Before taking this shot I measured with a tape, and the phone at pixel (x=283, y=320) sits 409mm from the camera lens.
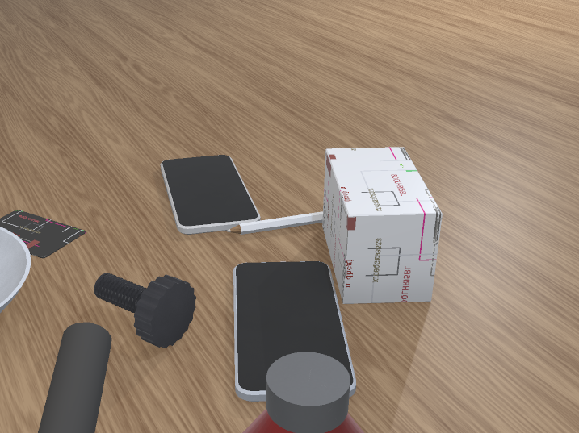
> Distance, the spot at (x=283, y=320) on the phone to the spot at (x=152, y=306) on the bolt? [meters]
0.074
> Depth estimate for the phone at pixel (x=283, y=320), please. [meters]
0.409
